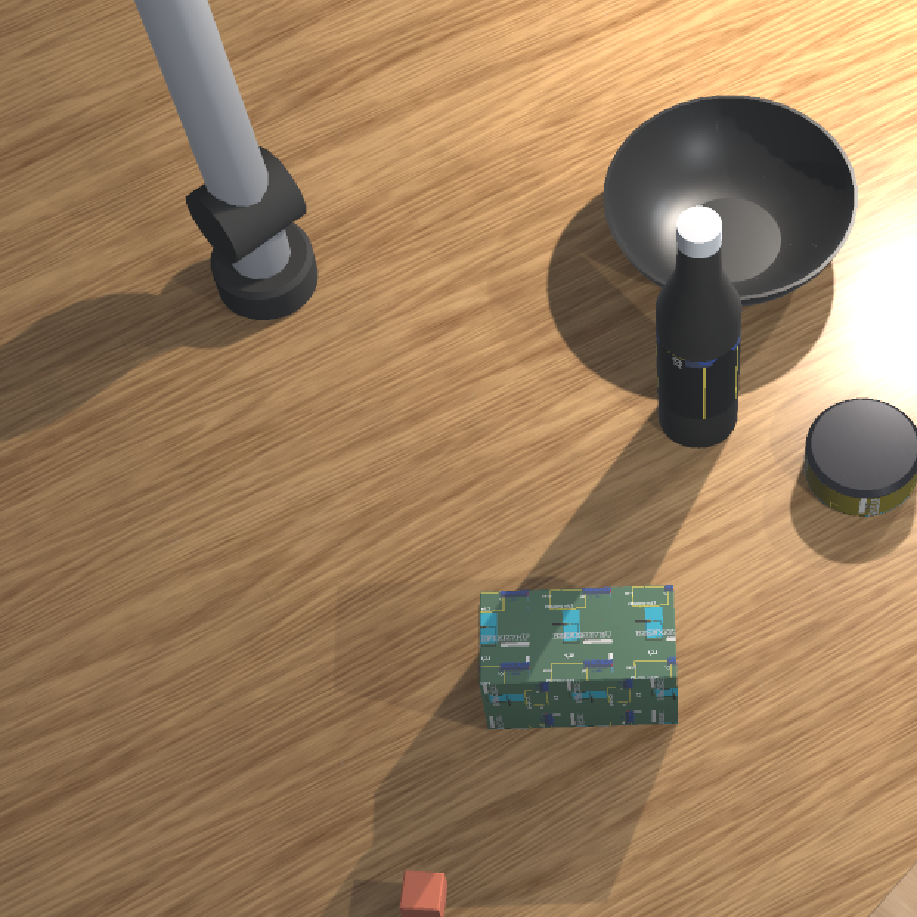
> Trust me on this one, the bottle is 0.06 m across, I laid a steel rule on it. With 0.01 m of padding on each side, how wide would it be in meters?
0.08 m
